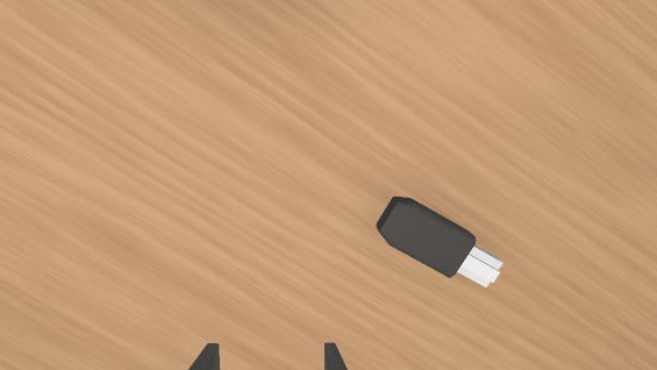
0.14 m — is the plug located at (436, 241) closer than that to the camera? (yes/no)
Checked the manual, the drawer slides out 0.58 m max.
no

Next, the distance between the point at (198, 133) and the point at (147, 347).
0.091 m

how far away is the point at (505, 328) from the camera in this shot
0.222 m

